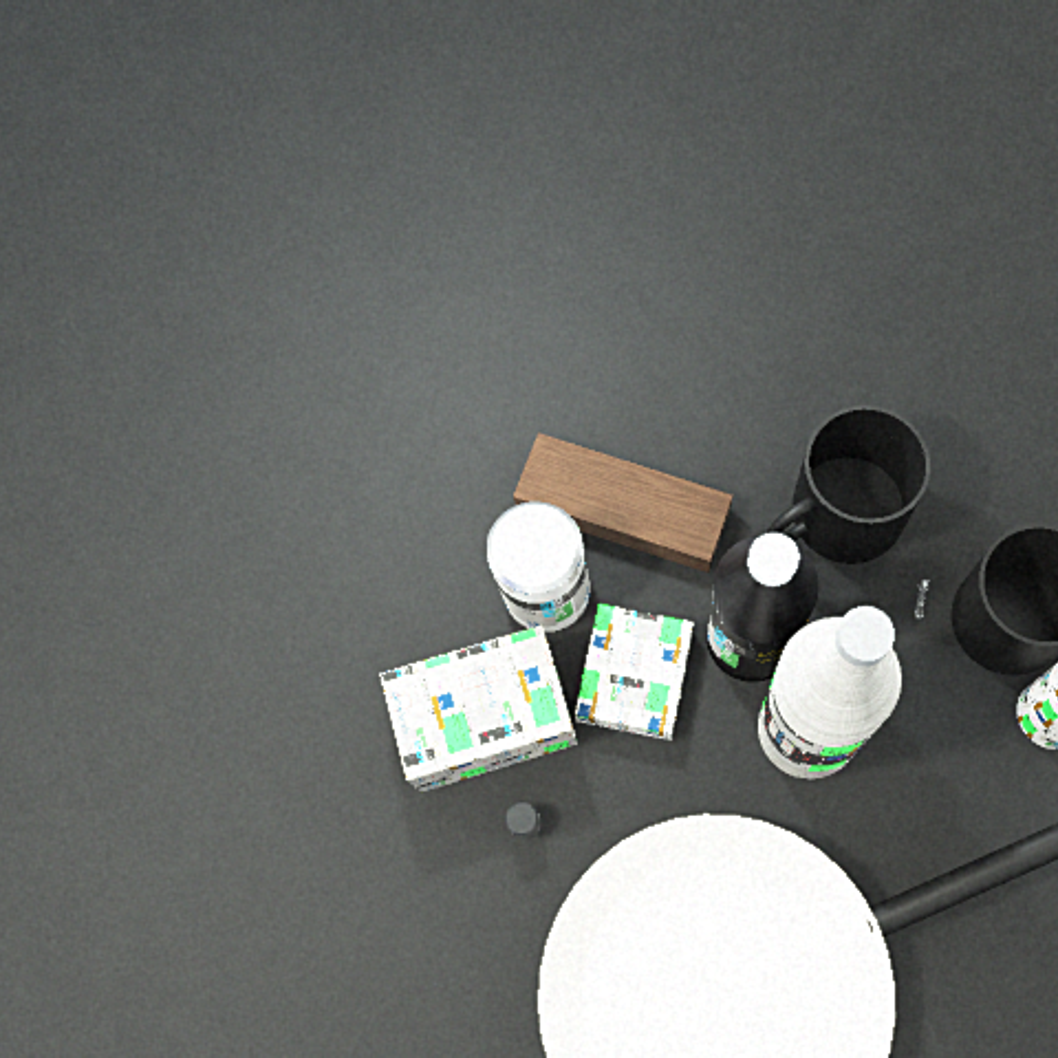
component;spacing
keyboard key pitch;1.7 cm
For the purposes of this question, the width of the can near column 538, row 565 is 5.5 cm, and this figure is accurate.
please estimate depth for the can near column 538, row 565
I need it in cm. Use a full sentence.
The camera is separated from the can near column 538, row 565 by 87 cm.
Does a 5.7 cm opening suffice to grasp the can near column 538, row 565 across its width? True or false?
true
